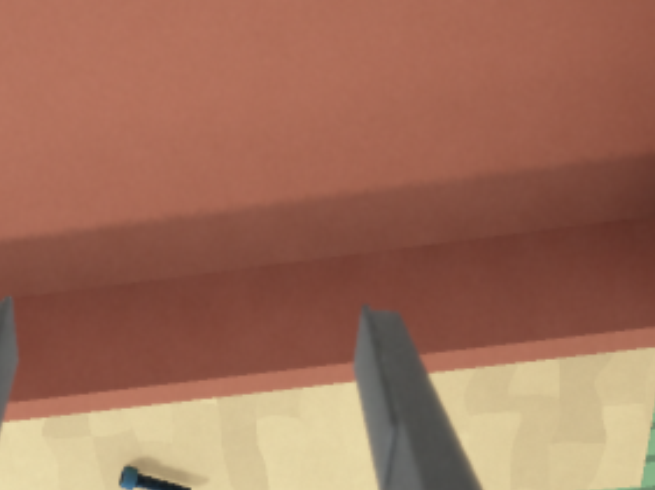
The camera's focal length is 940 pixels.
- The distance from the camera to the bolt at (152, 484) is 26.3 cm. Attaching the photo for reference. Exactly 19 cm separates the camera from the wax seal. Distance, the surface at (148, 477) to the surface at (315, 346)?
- It comes to 8.9 cm.
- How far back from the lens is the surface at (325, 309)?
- It's 21.2 cm away.
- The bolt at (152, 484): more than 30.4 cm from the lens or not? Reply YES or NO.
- NO
